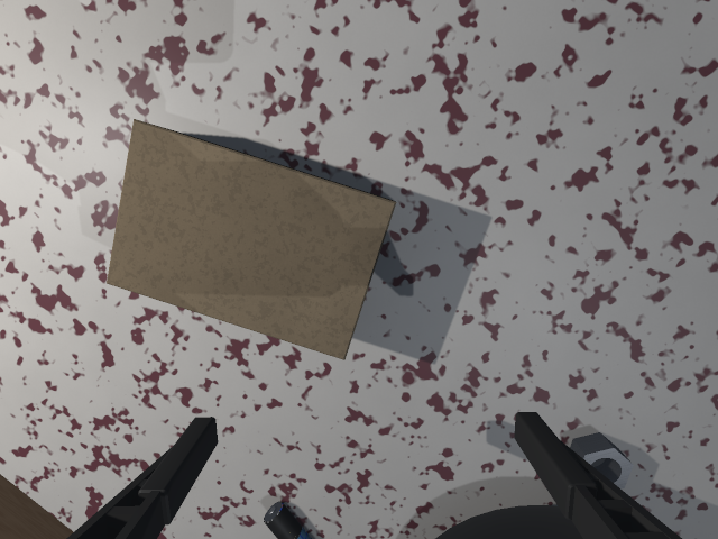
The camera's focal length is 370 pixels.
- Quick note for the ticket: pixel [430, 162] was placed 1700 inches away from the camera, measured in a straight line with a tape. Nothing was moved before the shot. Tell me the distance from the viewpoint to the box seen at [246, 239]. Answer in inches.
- It's 6.5 inches away.
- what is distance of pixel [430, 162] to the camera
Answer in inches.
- That 1700 inches doesn't fit this picture. I'd estimate 7.4 inches.
